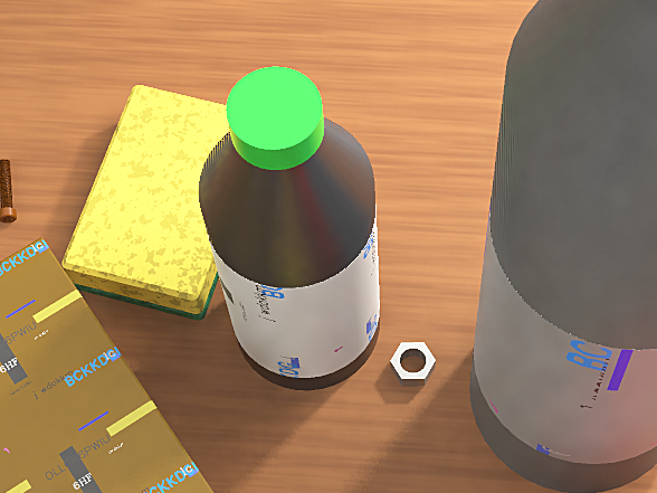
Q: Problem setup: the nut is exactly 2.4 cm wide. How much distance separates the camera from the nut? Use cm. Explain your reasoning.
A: Actual span = 2.4 cm (from the question)
Endpoints: (390, 363), (435, 363)
Apparent span = 435 - 390 = 45 px
Focal length ≈ 1460 px
Depth = focal length · actual span / apparent span = 1460 · 2.4 / 45 = 77.9 cm
